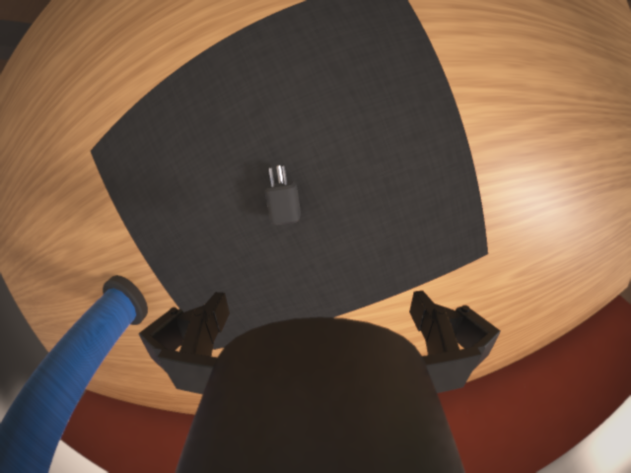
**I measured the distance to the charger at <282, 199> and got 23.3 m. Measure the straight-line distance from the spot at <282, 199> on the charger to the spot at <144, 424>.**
81.3 centimeters

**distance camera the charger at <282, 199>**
I think there's been a mix-up: it looks like 23.3 centimeters, not 23.3 m.

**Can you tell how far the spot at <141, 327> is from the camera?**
35.7 centimeters

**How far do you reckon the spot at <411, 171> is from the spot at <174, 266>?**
31.8 centimeters

